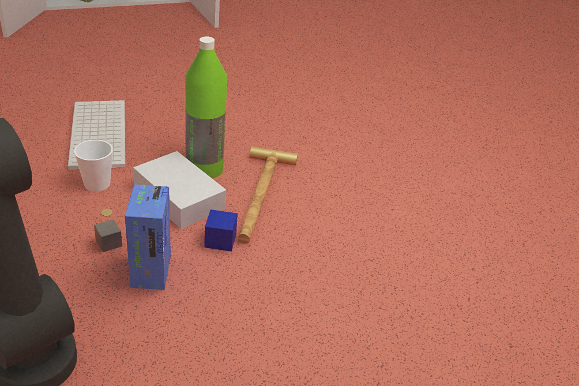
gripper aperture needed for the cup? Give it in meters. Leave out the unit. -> 0.07
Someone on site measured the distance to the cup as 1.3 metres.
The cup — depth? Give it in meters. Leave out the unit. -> 1.3
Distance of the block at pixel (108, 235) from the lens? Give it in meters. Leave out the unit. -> 1.18
